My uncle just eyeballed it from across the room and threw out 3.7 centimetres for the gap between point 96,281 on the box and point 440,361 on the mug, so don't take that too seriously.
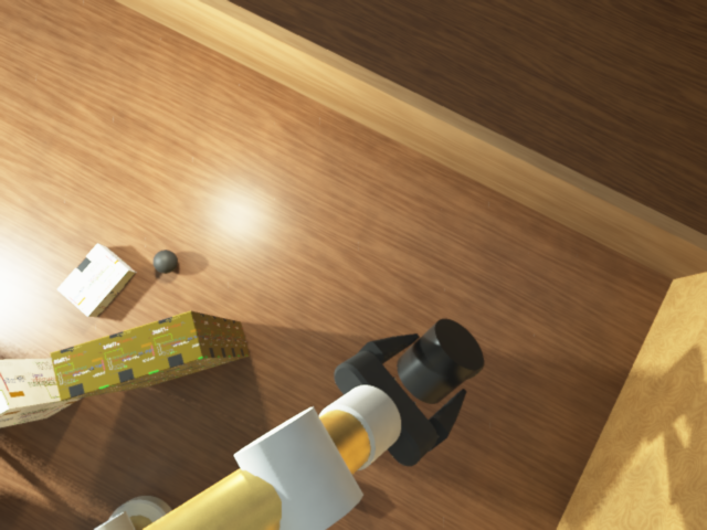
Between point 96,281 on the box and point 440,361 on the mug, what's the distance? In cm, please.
Approx. 59.5 centimetres.

